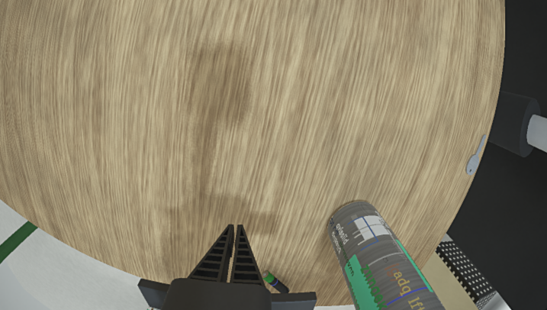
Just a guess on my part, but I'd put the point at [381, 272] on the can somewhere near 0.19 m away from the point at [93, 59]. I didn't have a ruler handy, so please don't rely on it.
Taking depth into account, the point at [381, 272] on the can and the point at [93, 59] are 0.28 m apart.
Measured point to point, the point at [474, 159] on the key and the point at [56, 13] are 0.49 m apart.
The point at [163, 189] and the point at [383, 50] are 0.22 m apart.
